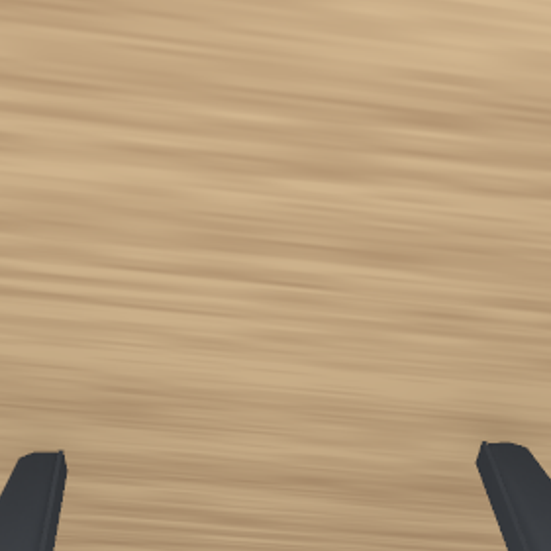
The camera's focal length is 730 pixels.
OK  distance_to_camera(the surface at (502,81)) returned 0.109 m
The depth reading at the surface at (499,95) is 0.11 m.
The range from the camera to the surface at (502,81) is 0.109 m.
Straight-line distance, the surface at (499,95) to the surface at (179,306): 0.062 m.
